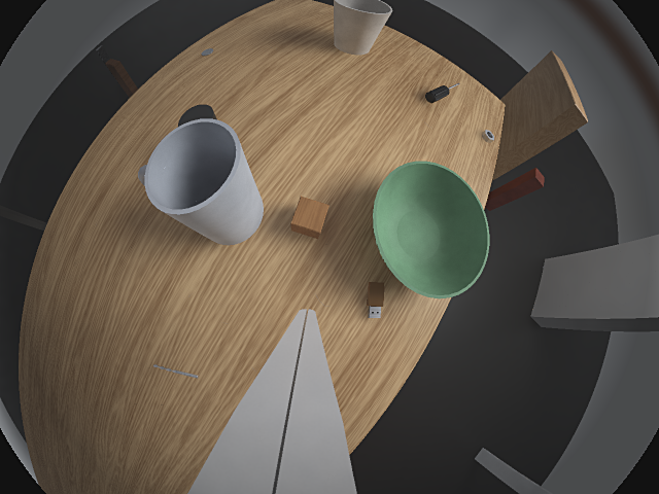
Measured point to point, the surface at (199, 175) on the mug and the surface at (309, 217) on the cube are 112 mm apart.
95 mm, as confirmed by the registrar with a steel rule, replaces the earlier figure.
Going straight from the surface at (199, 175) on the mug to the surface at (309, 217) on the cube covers 95 mm.
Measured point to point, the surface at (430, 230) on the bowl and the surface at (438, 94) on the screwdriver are 186 mm apart.
